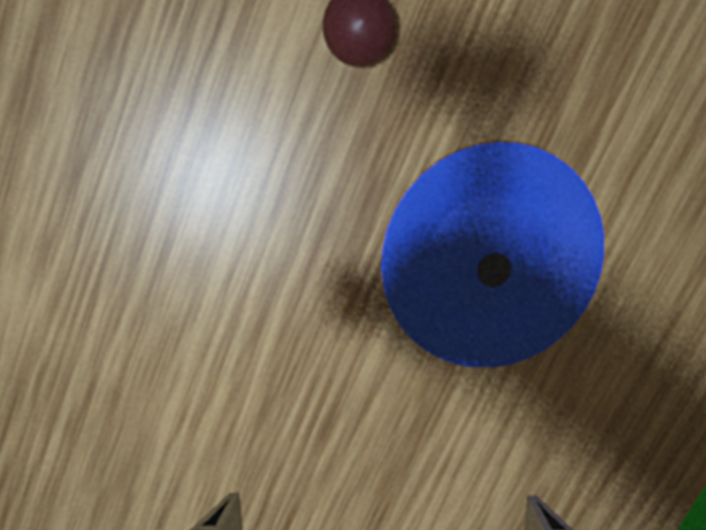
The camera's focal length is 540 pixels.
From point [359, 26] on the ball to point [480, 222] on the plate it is 14.7 centimetres.
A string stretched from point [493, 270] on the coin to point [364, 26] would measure 17.8 centimetres.
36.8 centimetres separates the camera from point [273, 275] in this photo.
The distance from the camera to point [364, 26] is 29.9 centimetres.
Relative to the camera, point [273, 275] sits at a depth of 36.8 centimetres.
